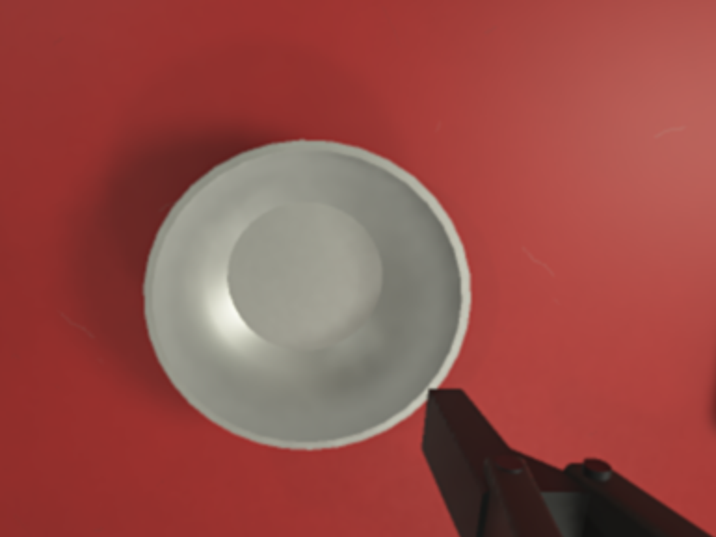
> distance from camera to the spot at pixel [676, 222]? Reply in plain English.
The camera is 28.7 centimetres from the spot at pixel [676, 222].
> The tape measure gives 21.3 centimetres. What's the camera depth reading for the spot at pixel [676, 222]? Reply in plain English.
Depth: 21.3 centimetres.
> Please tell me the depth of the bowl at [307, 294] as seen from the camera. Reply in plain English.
It's 20.5 centimetres away.
